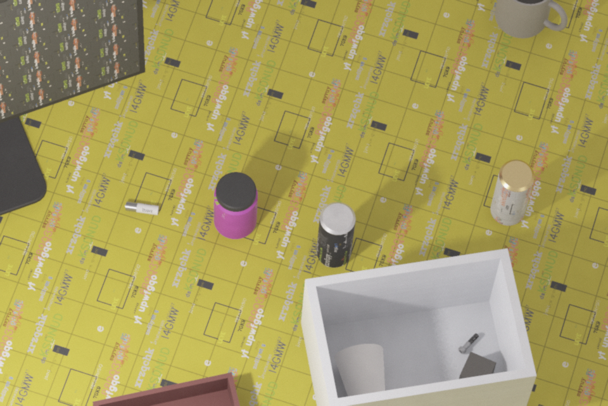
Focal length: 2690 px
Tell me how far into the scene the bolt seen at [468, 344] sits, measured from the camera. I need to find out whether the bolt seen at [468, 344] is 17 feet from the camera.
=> 13.2 feet
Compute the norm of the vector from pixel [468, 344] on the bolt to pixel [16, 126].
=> 2.5 feet
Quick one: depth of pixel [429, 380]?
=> 13.2 feet
